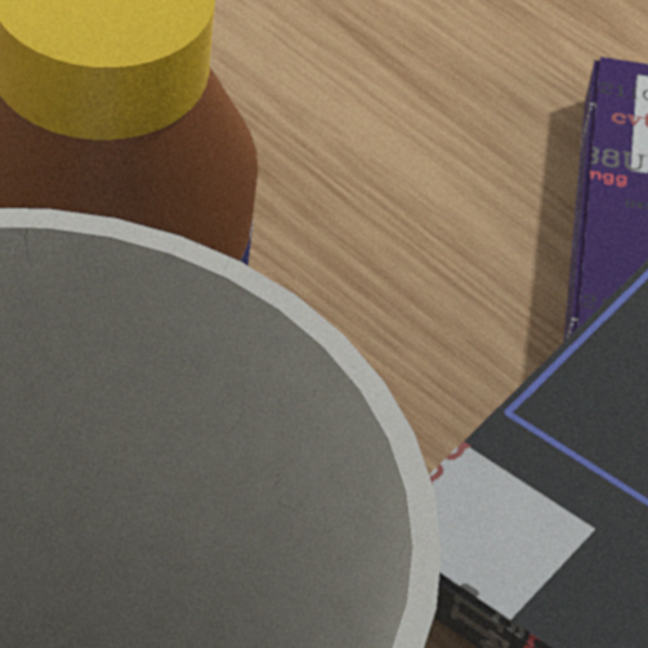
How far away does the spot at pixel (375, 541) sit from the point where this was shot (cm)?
29.1 cm
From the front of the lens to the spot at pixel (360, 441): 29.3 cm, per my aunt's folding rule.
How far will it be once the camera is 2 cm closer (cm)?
27.3 cm
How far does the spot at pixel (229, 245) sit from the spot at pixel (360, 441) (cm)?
7.9 cm
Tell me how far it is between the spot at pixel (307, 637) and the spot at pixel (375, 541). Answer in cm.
2.8 cm
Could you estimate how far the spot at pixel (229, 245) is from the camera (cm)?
36.6 cm
